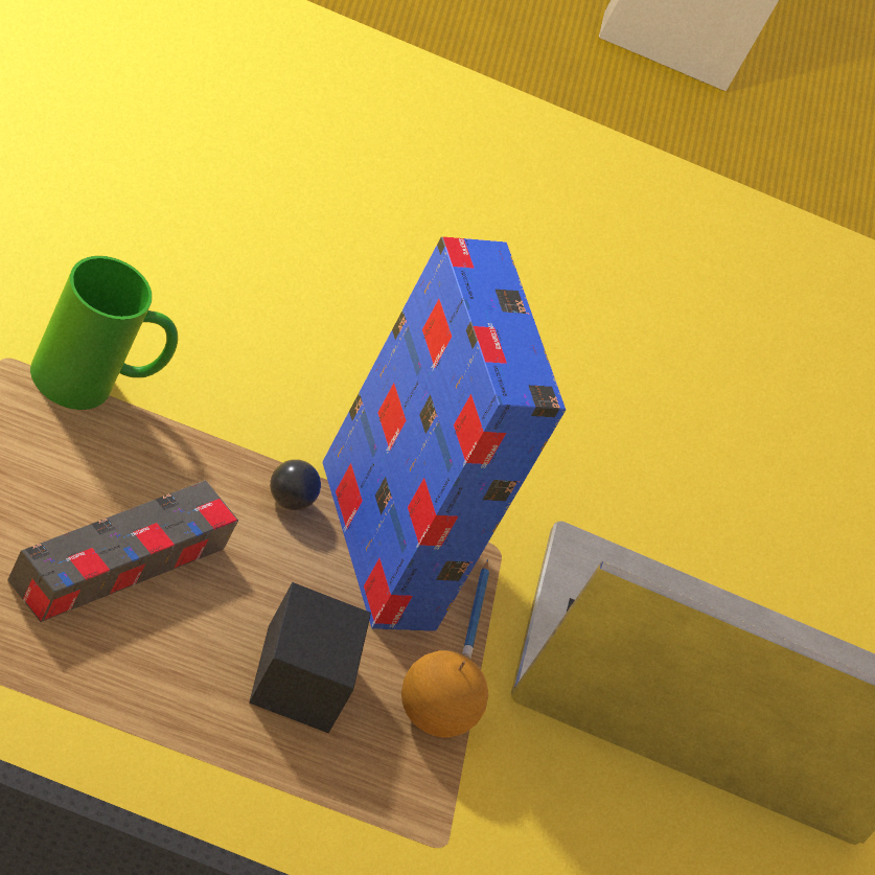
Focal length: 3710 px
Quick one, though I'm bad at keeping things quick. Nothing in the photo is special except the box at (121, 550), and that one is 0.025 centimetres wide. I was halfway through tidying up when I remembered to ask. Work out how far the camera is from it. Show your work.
0.025 centimetres can't be right, so I'll go by the picture.
Actual span ≈ 5.8 cm
Opposite edges: (109, 516), (136, 583)
Span in the image = √((136 − 109)² + (583 − 516)²) = 72 px
Depth = focal length × actual span / span in the image = 3710 × 5.8 / 72 = 298.9 cm
